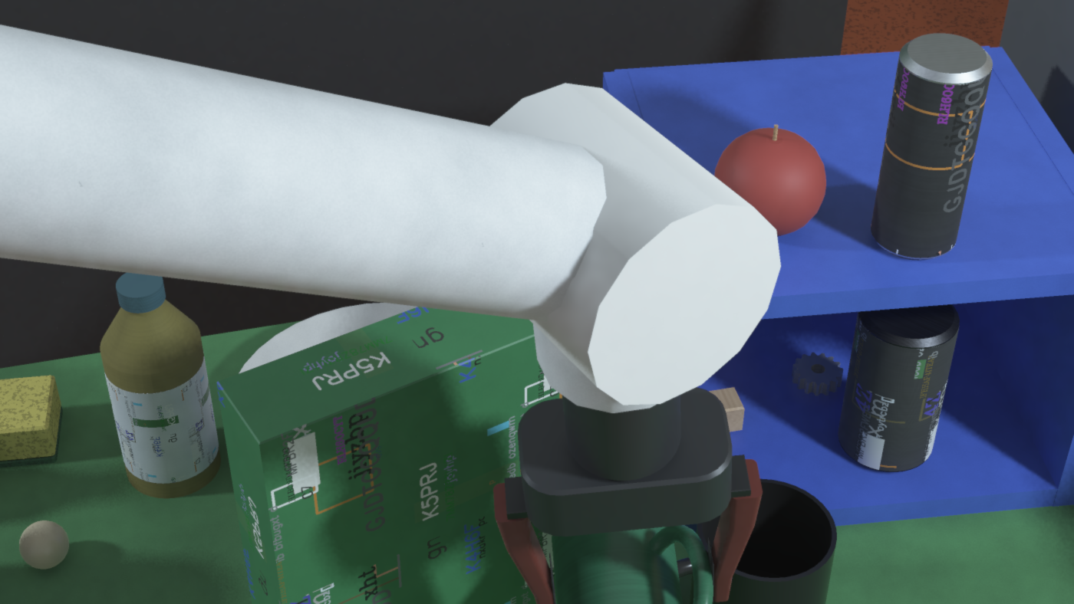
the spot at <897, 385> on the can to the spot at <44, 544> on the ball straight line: 56.9 cm
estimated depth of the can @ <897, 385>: 109.1 cm
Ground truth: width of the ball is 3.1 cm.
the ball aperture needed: 3.1 cm
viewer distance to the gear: 121.1 cm
